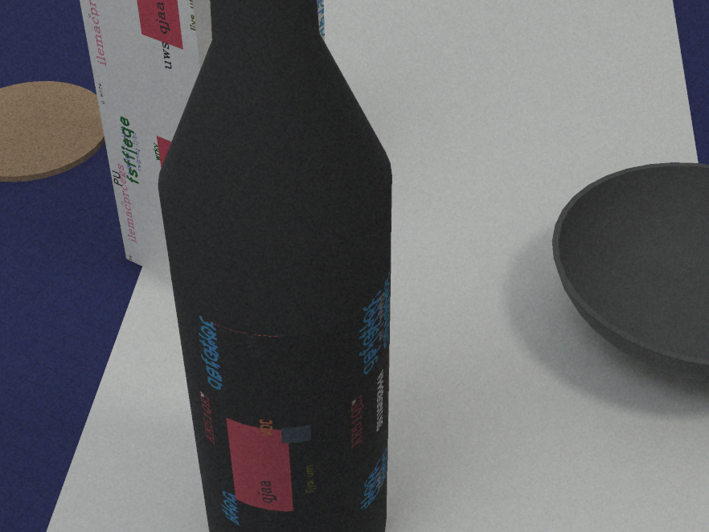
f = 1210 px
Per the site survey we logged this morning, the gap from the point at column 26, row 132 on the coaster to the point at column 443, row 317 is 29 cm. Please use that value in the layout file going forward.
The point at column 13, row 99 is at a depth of 75 cm.
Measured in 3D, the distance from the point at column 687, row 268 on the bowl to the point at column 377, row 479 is 23.9 cm.
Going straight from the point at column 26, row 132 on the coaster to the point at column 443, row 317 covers 29 cm.
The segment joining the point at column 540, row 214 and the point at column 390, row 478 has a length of 19.9 cm.
